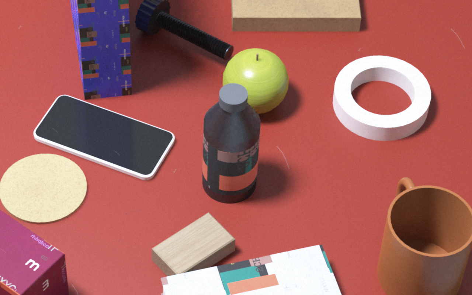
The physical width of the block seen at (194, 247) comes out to 0.05 m.
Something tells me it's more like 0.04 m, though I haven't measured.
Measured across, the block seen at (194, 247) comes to 0.05 m.
